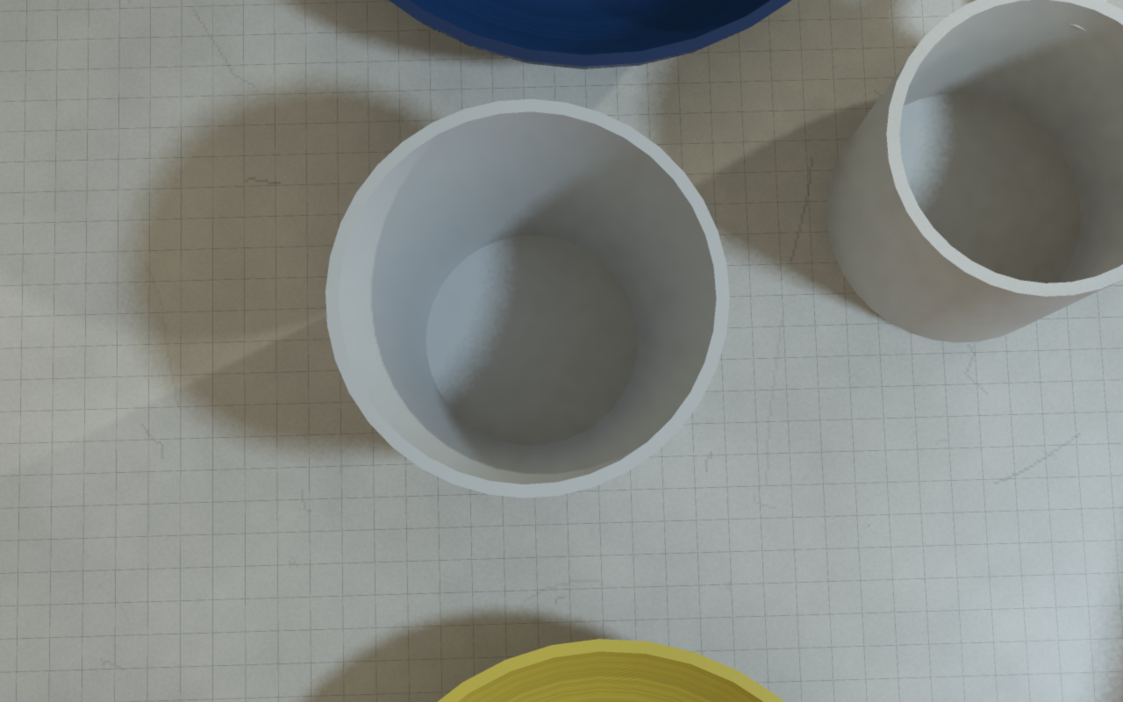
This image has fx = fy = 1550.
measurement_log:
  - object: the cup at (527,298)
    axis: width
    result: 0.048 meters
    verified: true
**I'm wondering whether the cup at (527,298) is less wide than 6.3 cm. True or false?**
true

